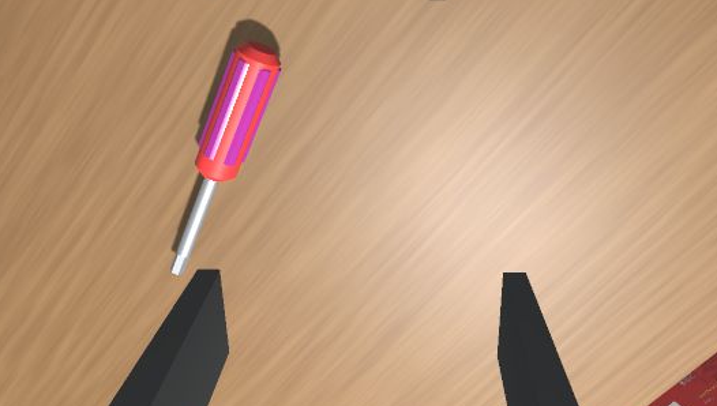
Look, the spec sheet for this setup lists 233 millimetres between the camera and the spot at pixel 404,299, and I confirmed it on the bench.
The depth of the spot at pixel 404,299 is 233 millimetres.
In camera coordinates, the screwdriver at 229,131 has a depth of 197 millimetres.
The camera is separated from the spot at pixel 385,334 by 240 millimetres.
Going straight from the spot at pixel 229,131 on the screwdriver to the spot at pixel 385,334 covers 96 millimetres.
